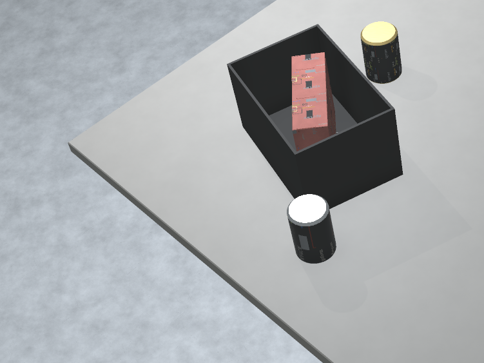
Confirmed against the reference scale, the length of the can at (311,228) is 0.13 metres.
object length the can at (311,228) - 0.13 metres
